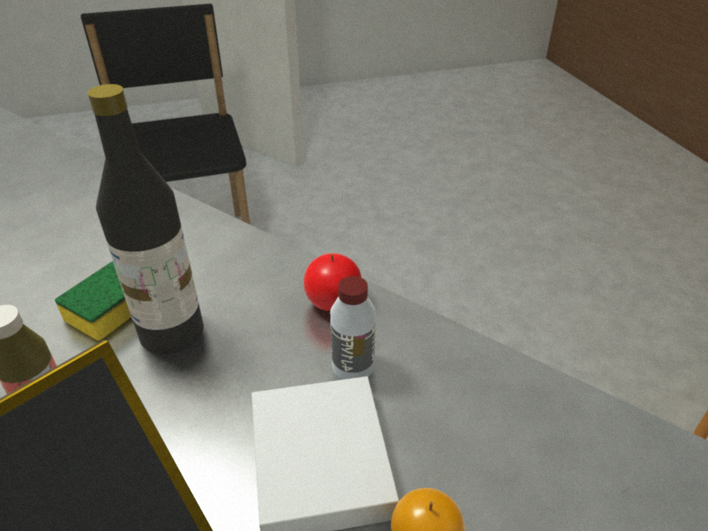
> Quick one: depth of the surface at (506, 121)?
322.6 centimeters
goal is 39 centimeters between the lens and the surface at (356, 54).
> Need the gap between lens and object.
357.6 centimeters
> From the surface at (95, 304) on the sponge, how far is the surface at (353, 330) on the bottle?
31.8 centimeters
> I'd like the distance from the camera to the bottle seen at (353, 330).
60.2 centimeters
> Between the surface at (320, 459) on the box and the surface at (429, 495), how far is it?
10.8 centimeters
